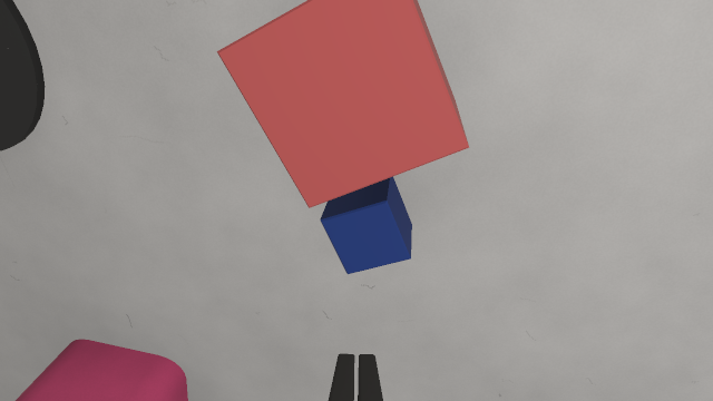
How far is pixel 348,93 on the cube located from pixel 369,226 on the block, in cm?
Roughly 5.9 cm in a straight line.
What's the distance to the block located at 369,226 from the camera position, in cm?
That's 15.2 cm.
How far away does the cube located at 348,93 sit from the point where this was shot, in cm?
Roughly 10.6 cm.
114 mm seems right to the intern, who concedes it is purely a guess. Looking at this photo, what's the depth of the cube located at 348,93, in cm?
10.6 cm or so.
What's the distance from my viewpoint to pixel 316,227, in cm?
Around 18.7 cm.
